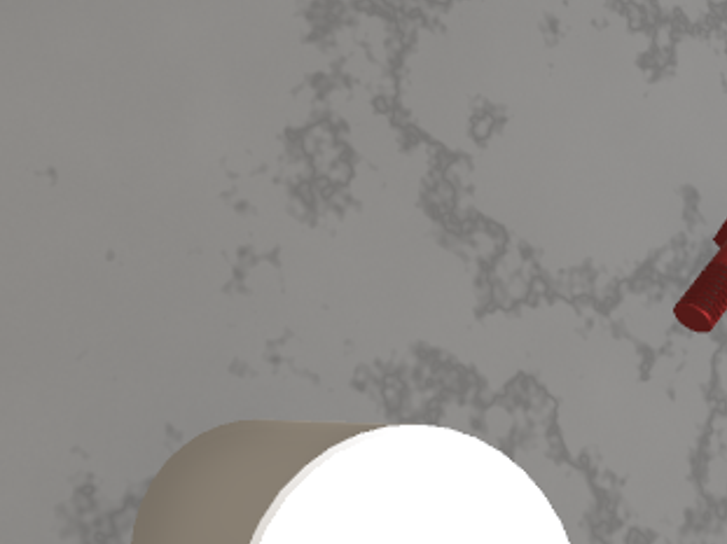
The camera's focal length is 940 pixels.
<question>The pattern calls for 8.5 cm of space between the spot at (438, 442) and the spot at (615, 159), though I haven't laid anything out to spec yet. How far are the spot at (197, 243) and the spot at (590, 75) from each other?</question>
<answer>Roughly 9 cm.</answer>
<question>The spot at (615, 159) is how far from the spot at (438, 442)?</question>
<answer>Roughly 10.7 cm.</answer>
